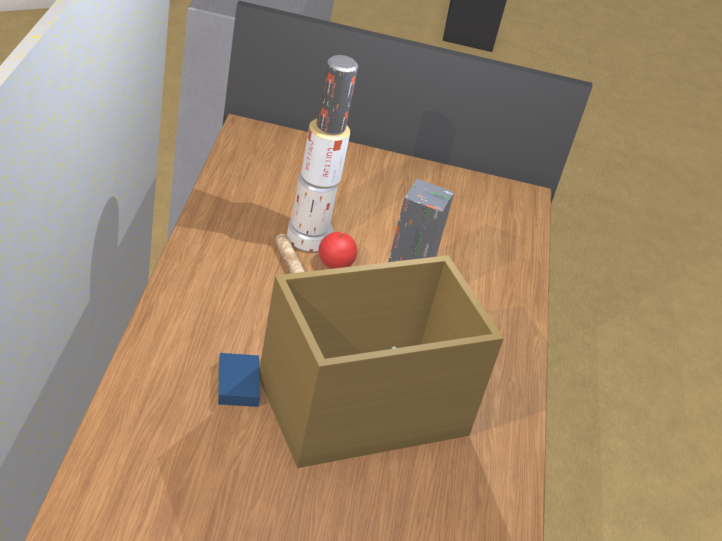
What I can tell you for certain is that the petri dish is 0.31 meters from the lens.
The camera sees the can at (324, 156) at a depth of 2 meters.
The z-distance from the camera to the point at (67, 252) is 1.99 meters.
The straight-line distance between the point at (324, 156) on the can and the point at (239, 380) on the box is 0.45 meters.
